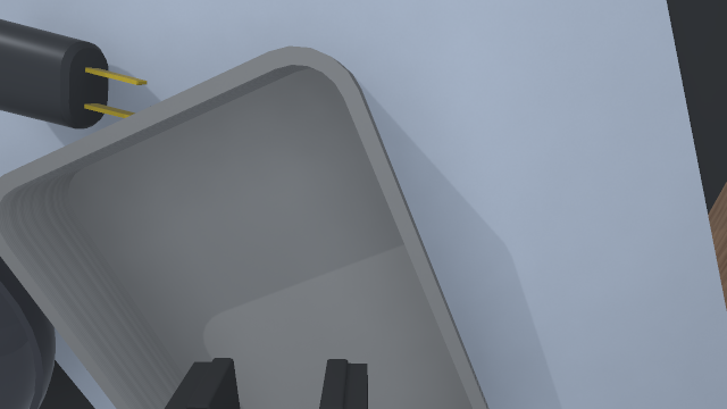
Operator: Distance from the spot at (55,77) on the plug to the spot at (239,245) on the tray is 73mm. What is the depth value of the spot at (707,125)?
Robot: 128mm from the camera.
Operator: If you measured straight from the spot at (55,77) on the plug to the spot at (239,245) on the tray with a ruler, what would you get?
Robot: Straight line: 73mm.
